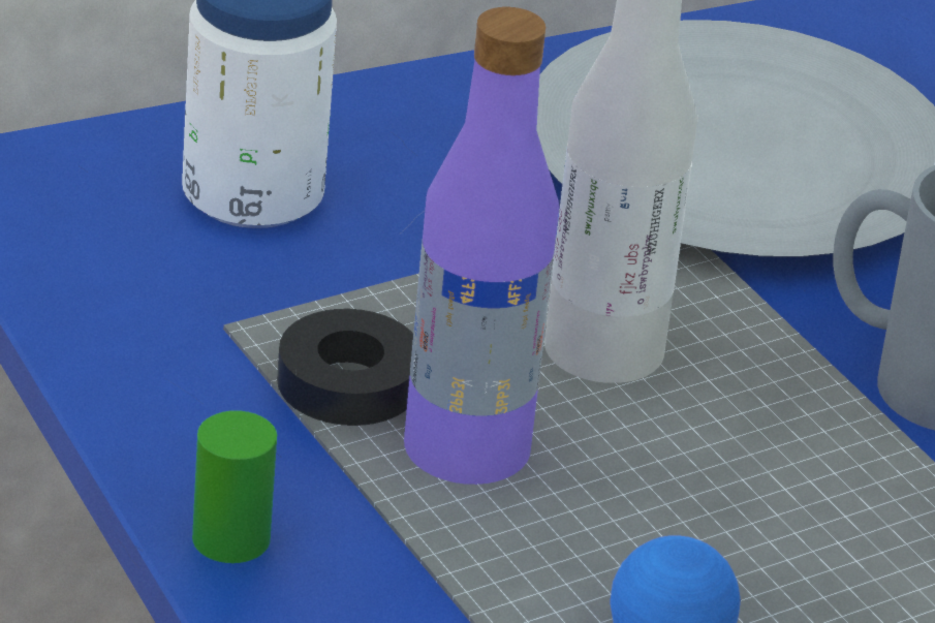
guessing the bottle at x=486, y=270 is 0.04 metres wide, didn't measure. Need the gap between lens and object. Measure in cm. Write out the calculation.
Real size ≈ 5.9 cm
Endpoints: (423, 239), (553, 251)
Size in pixels = √((553 − 423)² + (251 − 239)²) = 131 px
Focal length ≈ 3360 px
Distance from the camera = focal length × real size / size in pixels = 3360 × 5.9 / 131 = 151.3 cm
